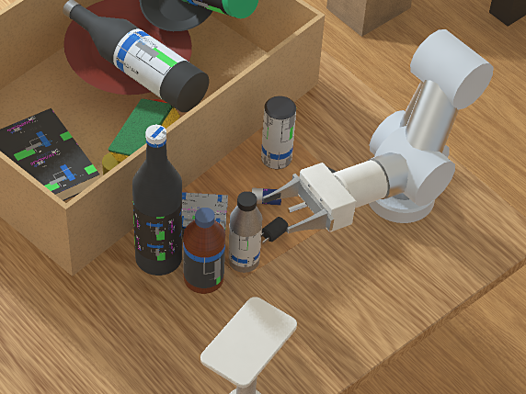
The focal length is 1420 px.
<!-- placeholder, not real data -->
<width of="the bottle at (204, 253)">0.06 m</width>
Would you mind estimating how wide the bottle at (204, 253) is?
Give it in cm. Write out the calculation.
Depth ≈ 219.1 cm
Edge pixels: (184, 250), (224, 250)
Size in the image = 224 - 184 = 40 px
True size = depth × size in the image / focal length = 219.1 × 40 / 1420 = 6.2 cm
